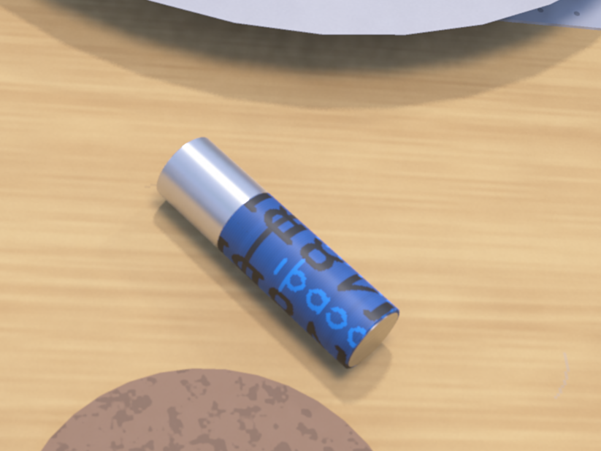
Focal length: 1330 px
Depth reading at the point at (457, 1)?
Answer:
Approx. 36.9 centimeters
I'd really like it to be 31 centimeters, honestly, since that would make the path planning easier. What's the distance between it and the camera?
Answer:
Approx. 36.9 centimeters
